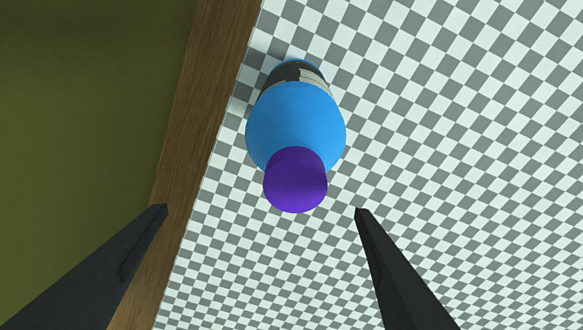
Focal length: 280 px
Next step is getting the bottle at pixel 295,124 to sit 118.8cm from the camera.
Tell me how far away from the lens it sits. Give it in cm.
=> Around 15.1cm.
